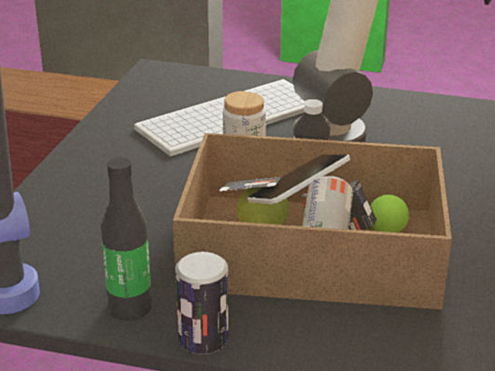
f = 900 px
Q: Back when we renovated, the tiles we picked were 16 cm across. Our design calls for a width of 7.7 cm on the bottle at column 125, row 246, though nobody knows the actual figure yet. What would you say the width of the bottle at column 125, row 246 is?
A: Approximately 5.8 cm
